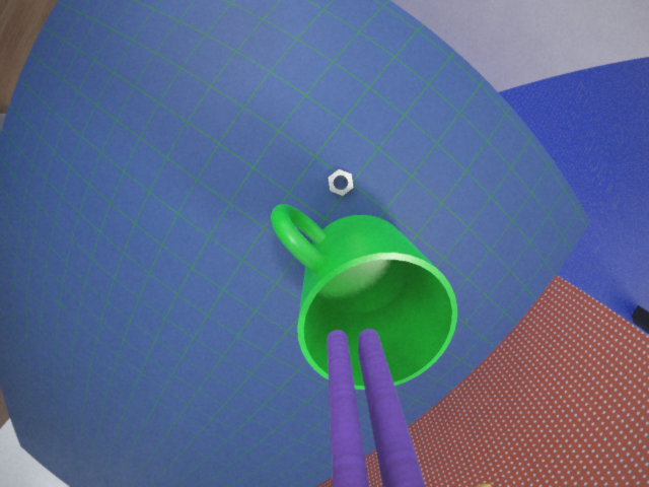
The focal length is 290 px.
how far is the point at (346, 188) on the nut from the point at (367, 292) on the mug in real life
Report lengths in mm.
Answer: 83
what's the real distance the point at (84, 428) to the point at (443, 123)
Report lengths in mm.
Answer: 651
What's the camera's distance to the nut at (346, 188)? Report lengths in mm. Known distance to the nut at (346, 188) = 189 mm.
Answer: 189
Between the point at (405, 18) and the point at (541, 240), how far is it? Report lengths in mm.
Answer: 213
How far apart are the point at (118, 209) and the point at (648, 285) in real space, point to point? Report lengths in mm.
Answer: 2616
